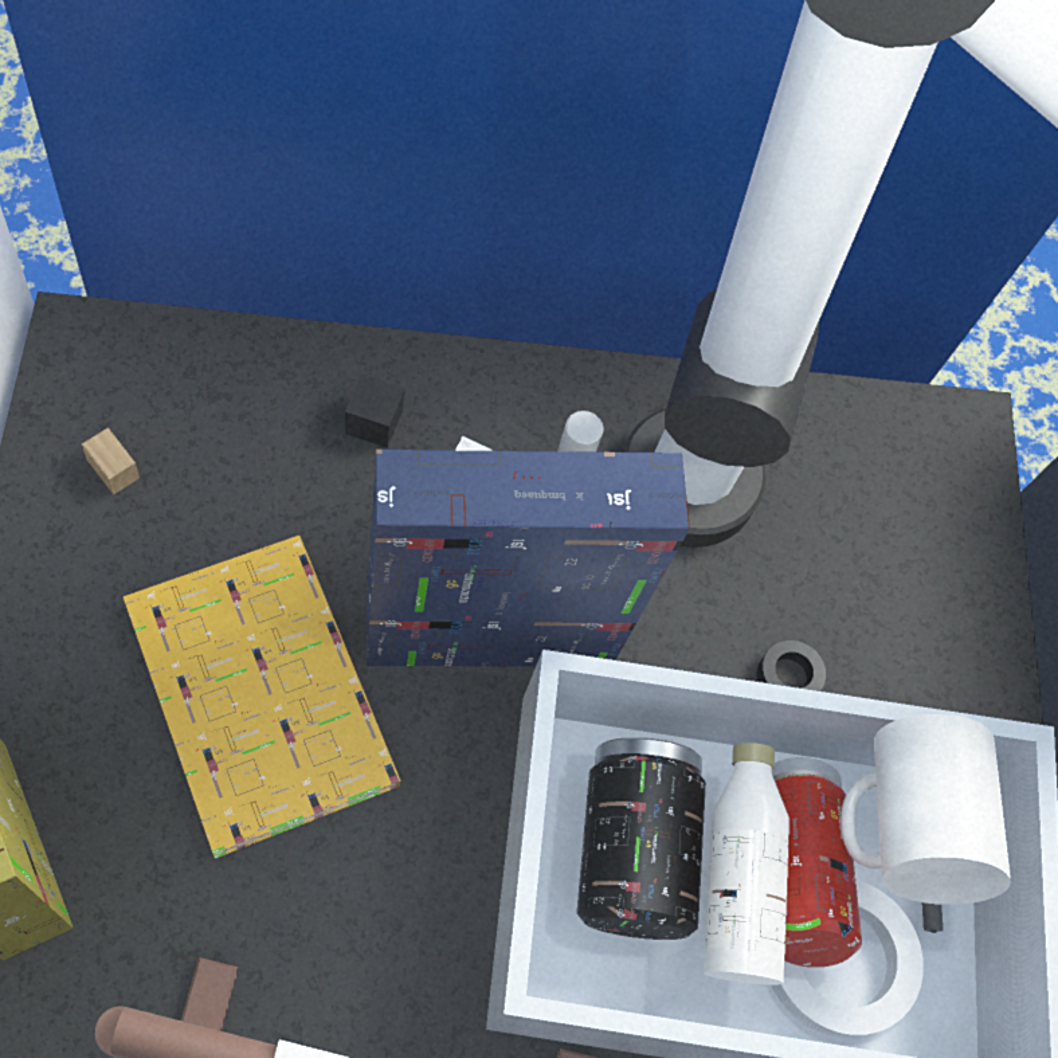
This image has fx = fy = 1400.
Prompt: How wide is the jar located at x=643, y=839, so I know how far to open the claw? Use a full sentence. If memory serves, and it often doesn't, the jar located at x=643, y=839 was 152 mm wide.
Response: The true width of the jar located at x=643, y=839 is 85 mm.

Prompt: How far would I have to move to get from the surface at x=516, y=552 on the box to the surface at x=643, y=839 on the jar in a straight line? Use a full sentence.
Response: The distance from the surface at x=516, y=552 on the box to the surface at x=643, y=839 on the jar is 242 mm.

